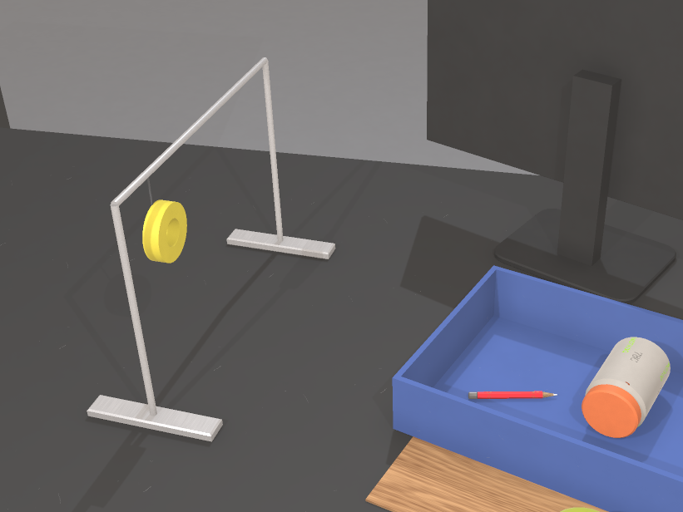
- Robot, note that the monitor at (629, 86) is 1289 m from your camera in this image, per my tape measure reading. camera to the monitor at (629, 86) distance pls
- It looks closer to 1289 mm, so I'd double-check that 1289 m.
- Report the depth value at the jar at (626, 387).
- I'd estimate 1104 mm.
